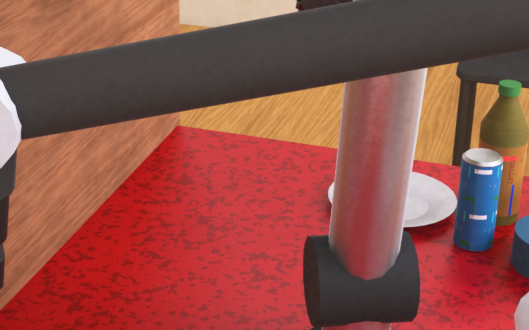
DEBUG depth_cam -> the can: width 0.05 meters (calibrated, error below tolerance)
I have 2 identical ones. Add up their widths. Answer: 0.1 meters.
